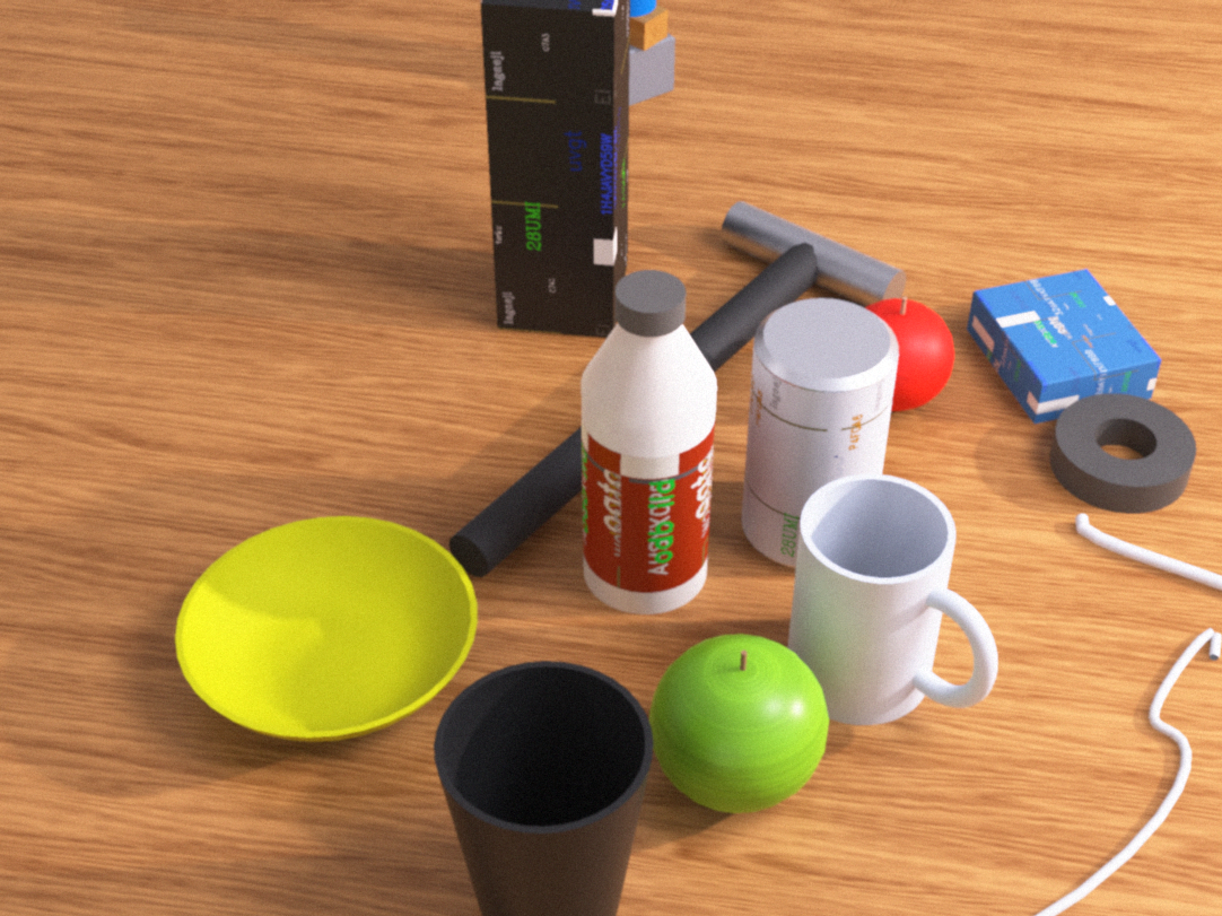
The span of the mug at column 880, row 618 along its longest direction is 0.11 m.
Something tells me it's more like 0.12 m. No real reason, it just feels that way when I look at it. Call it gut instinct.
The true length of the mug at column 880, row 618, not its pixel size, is 0.11 m.
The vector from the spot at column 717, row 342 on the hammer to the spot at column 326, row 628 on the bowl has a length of 0.27 m.
